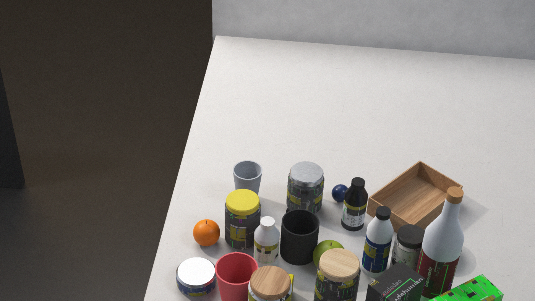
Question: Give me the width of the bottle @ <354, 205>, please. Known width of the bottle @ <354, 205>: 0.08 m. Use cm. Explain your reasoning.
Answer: Actual span = 8.0 cm, as given
There's nothing to calculate: the width is 8.0 cm.
